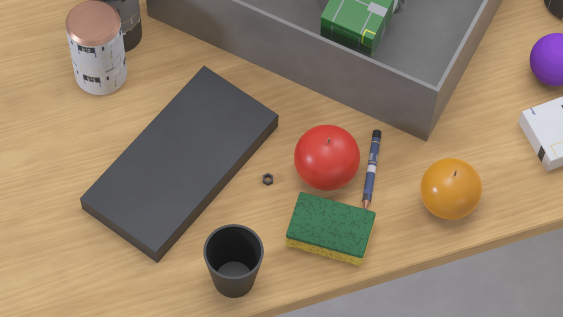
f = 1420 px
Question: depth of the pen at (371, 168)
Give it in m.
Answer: 1.73m, roughly.

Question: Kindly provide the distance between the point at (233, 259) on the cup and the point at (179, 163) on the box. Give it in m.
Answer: Close to 0.14m.

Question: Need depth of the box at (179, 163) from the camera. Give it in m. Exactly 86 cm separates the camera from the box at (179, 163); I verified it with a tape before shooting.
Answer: It's 0.86m away.

